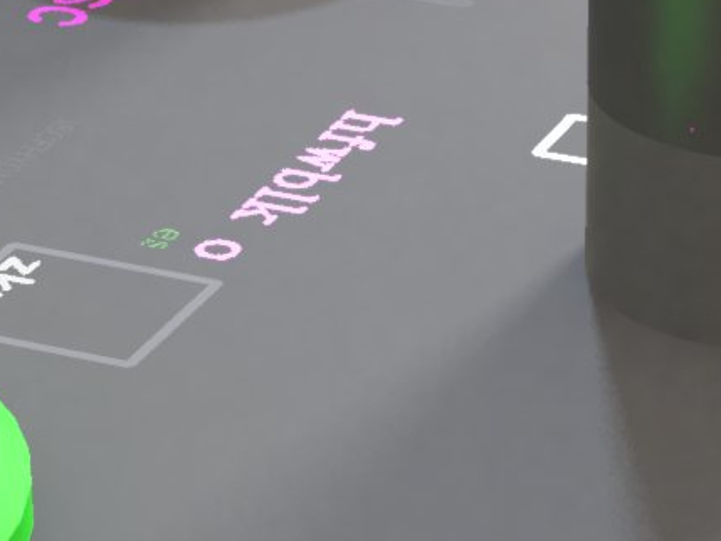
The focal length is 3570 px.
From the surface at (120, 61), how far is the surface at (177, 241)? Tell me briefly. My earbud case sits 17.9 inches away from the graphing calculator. 3.9 inches
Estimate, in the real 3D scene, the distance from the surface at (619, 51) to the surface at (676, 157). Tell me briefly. Estimated: 0.9 inches.
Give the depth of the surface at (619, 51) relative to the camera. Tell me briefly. About 26.7 inches from the camera.
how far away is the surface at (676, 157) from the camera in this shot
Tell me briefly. Maybe 26.6 inches.
